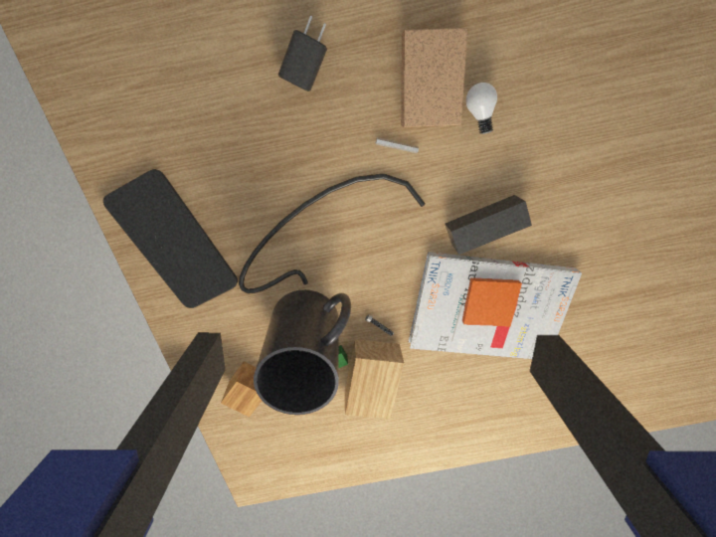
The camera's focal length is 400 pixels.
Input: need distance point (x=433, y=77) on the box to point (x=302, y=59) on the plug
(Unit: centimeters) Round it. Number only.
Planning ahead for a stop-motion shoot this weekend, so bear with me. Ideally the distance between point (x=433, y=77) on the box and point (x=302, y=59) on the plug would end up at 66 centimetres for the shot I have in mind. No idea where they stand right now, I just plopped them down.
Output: 12
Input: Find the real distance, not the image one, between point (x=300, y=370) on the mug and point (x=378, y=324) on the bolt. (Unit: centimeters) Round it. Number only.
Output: 10
